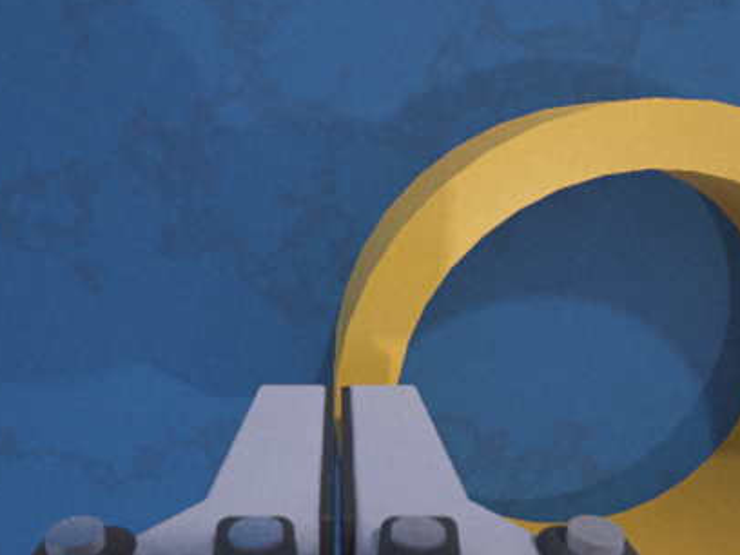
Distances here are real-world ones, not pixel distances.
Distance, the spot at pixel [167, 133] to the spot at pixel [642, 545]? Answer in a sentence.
Between the spot at pixel [167, 133] and the spot at pixel [642, 545], the distance is 120 millimetres.
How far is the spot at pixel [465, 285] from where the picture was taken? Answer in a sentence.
The spot at pixel [465, 285] is at a depth of 126 millimetres.
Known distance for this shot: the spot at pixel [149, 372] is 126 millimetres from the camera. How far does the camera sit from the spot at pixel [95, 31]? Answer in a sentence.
Seen from the camera, the spot at pixel [95, 31] lies at a depth of 112 millimetres.
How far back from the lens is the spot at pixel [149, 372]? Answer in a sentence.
The spot at pixel [149, 372] is at a depth of 126 millimetres.
